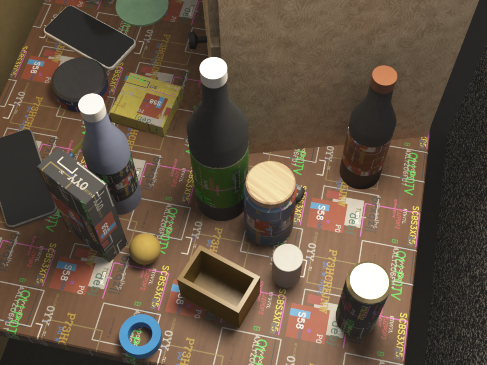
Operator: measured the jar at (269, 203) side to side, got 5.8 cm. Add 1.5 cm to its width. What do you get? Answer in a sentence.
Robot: It works out to 7.3 cm.
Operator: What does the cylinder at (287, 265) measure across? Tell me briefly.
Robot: 3.3 cm wide.
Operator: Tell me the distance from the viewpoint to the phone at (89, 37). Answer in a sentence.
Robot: The camera is 106.5 cm from the phone at (89, 37).
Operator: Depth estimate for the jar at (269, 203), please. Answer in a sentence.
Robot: The depth is 81.4 cm.
